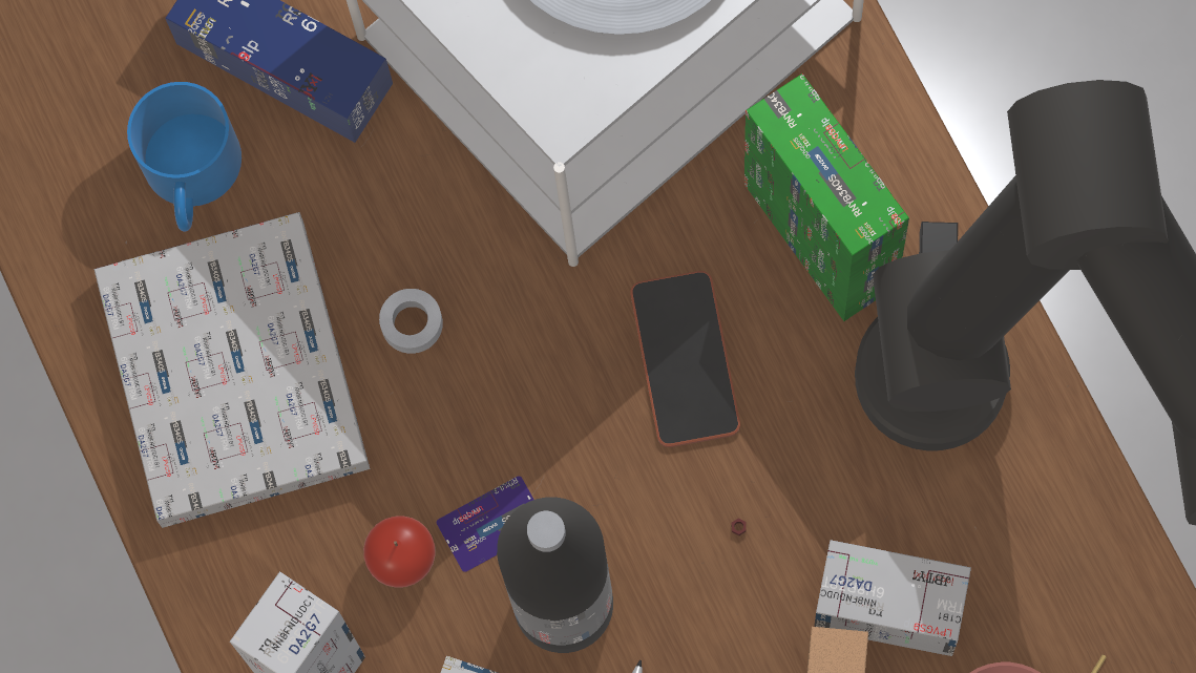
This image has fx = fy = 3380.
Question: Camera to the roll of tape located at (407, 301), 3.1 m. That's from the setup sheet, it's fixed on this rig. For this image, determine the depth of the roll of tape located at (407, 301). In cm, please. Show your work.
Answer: Distance from the camera ~ 310.0 cm (your figure)
There's nothing to calculate: the depth is 310.0 cm.
